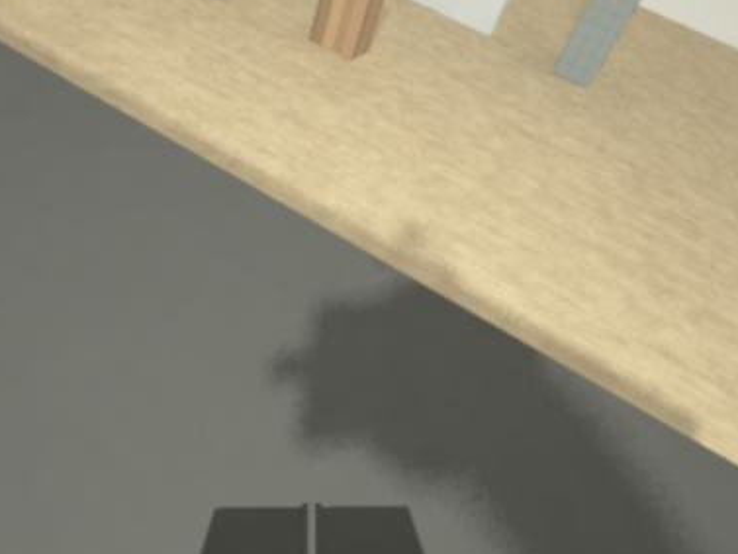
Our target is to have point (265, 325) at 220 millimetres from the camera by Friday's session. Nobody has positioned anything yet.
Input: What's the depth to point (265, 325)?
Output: It's about 351 millimetres away.
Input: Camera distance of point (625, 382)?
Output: I'd estimate 1431 millimetres.
